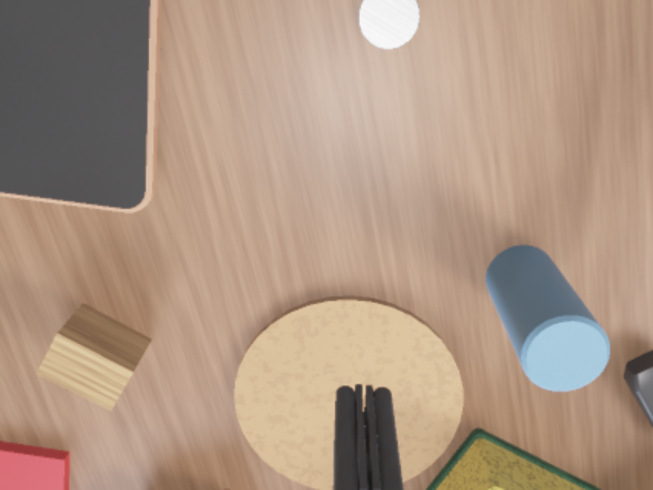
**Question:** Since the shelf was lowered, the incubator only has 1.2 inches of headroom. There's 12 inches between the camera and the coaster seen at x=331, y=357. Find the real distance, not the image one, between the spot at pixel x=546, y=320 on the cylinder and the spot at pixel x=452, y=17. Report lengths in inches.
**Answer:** around 4.7 inches

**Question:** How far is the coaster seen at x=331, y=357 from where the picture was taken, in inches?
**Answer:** 12 inches

